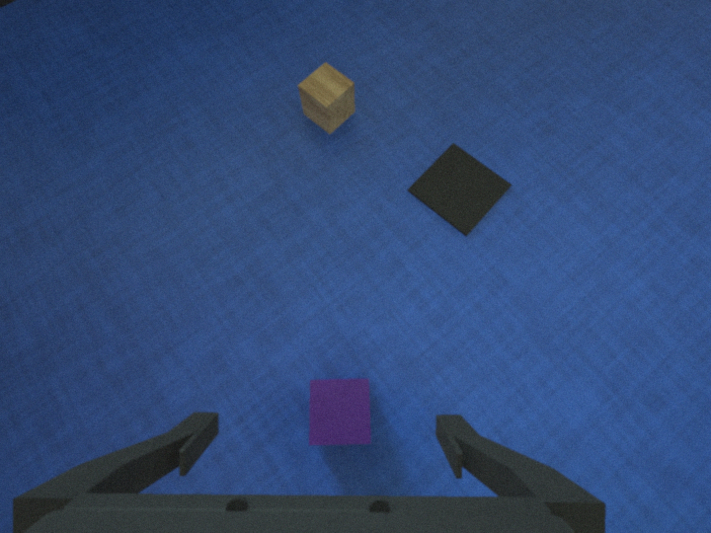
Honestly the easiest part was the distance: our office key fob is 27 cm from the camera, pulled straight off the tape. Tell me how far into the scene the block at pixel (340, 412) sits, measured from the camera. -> Its depth is about 17.3 cm.
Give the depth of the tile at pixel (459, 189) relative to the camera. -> The depth is 24.1 cm.
